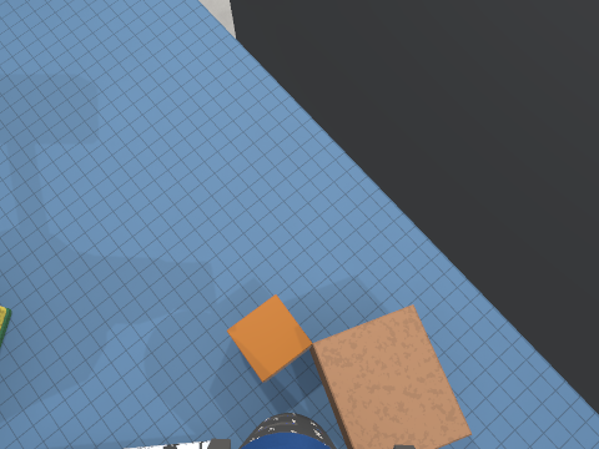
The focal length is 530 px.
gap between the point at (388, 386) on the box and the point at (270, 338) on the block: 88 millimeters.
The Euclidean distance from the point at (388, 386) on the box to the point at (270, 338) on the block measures 88 millimeters.
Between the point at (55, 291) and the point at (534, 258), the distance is 779 millimeters.
